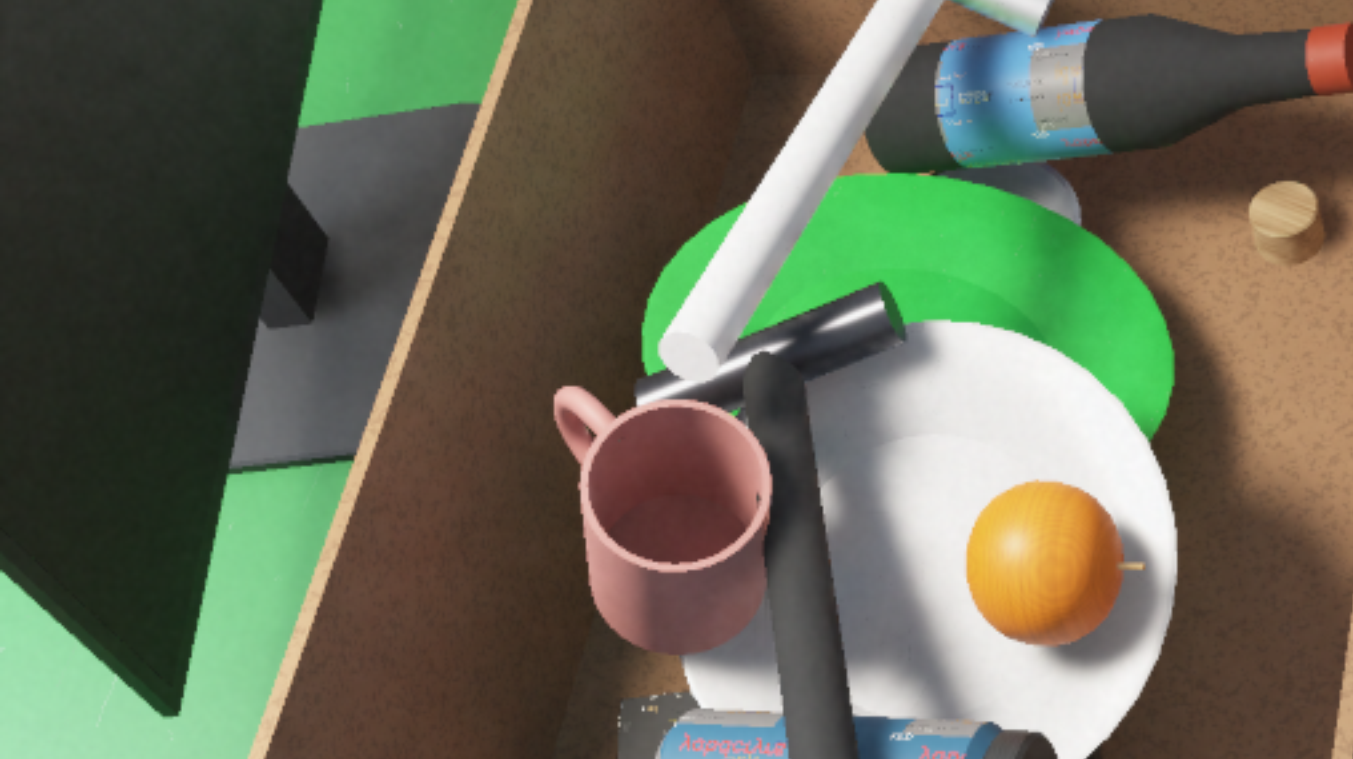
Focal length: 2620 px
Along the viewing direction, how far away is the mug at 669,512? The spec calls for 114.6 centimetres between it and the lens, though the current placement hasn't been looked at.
106.2 centimetres
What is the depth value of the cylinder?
120 centimetres
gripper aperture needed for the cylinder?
3.1 centimetres
